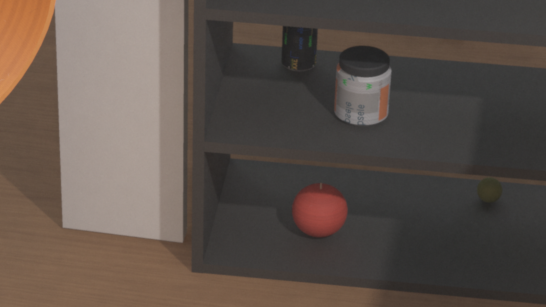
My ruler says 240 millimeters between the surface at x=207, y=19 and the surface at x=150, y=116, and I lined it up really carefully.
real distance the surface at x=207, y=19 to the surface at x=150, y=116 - 240 millimeters
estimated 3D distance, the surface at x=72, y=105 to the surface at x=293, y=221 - 398 millimeters
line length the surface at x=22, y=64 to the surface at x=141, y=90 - 2064 millimeters
